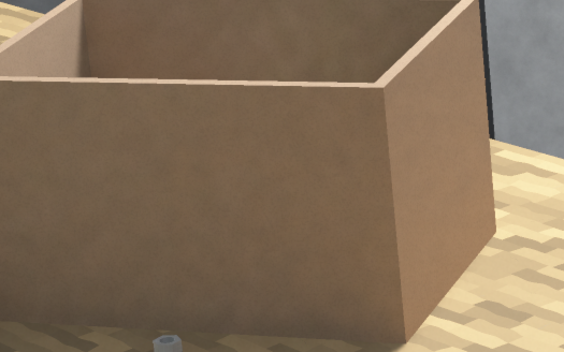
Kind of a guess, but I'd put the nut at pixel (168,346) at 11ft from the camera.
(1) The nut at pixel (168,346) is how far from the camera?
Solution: About 5.9ft
